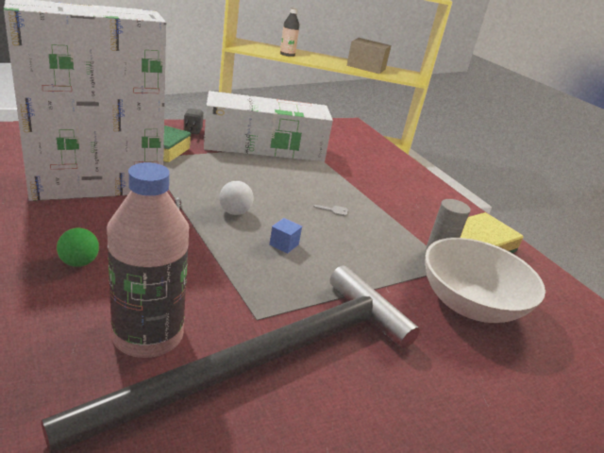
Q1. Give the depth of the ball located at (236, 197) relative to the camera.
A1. 65 centimetres

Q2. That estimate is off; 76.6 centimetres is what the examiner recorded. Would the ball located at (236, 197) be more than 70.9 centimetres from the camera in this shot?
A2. yep

